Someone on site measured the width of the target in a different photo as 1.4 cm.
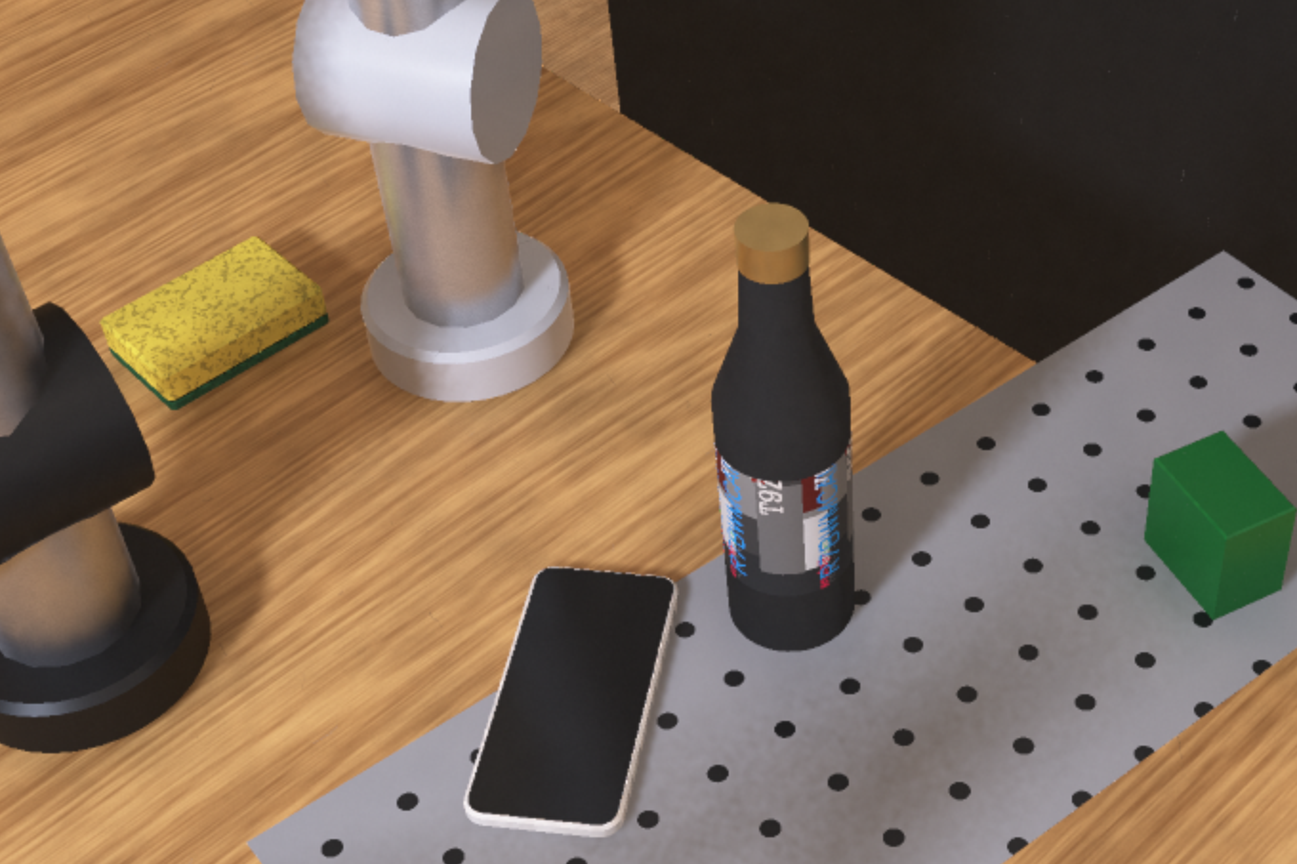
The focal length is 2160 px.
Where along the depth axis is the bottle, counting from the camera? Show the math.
True span ≈ 5.8 cm
Edge pixels: (714, 430), (850, 425)
Apparent span = √((850 - 714)² + (430 - 425)²) = 136 px
Distance from the camera = focal length · true span / apparent span = 2160 · 5.8 / 136 = 92.1 cm
